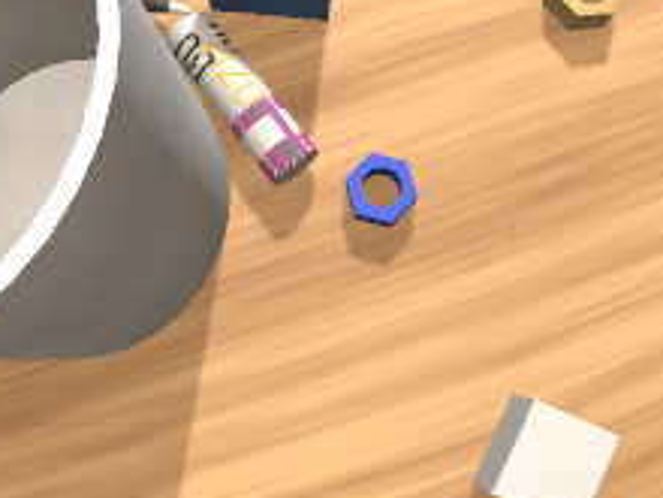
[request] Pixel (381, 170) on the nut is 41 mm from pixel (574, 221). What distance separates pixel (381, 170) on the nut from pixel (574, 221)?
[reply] 41 mm
